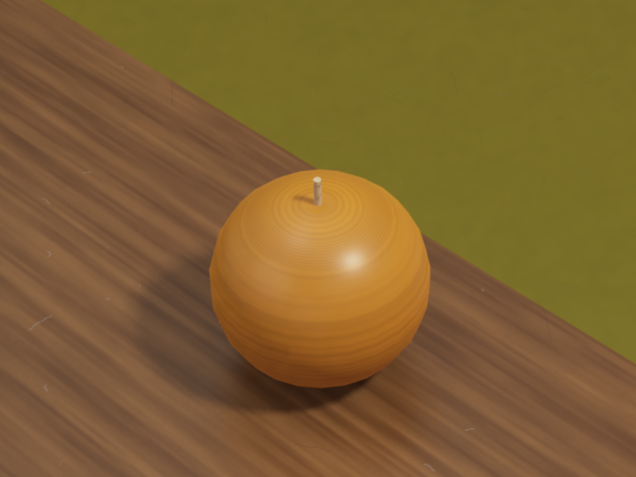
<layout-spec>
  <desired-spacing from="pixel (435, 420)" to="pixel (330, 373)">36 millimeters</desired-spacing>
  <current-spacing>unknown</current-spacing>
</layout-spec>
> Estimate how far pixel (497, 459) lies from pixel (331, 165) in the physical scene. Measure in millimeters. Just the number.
1357
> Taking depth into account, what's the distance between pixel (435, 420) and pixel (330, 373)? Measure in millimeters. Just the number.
43
